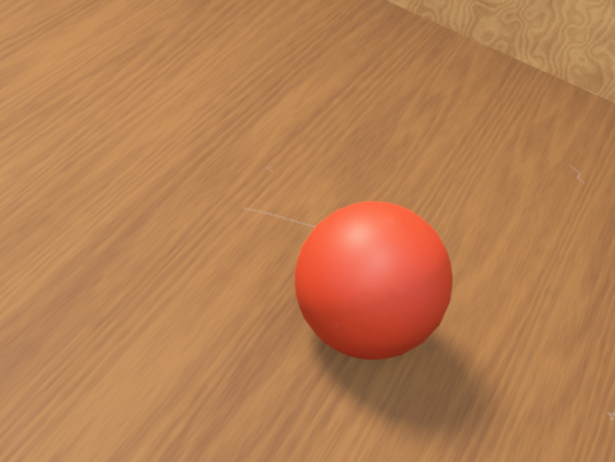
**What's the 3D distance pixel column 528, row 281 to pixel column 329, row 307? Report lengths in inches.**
About 4 inches

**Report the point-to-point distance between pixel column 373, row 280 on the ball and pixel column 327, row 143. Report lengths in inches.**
About 5 inches

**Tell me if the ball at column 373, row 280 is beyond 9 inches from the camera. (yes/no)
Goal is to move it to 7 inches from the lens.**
Yes

